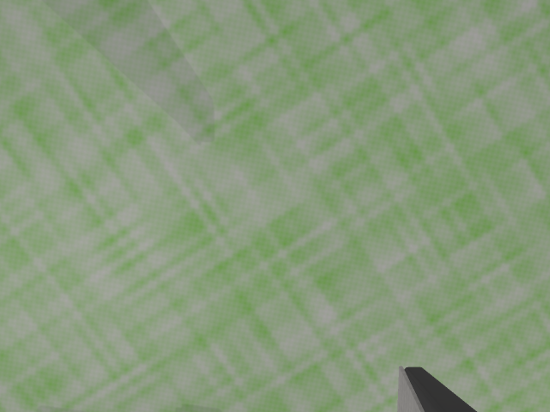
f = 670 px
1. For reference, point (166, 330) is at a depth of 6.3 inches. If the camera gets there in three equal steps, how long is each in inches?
2.1
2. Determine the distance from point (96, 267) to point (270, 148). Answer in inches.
1.9
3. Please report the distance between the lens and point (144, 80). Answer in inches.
5.9
